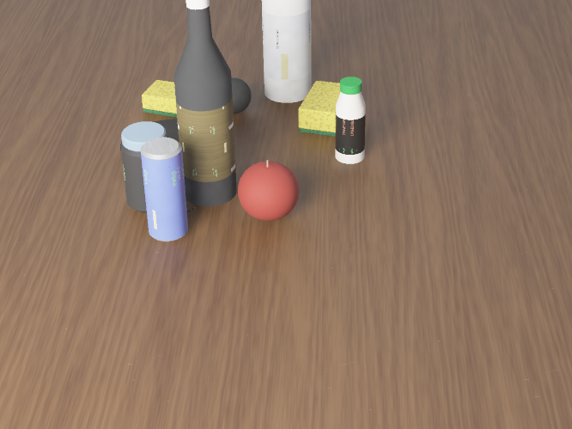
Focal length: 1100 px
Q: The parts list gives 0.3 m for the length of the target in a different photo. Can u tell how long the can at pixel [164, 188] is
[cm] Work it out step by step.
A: Distance: about 143.2 cm
Opposite edges: (160, 137), (168, 241)
Apparent span = sqrt((168 - 160)^2 + (241 - 137)^2) = 104 px
Physical span = distance * apparent span / focal length = 143.2 * 104 / 1100 = 13.5 cm
